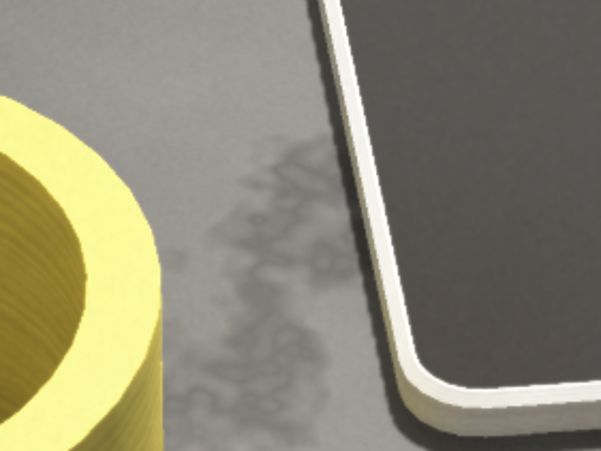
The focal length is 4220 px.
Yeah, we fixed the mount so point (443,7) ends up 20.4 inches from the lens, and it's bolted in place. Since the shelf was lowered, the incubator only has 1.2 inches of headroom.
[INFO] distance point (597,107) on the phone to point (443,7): 1.1 inches
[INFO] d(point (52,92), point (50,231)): 3.1 inches
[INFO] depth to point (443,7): 20.4 inches
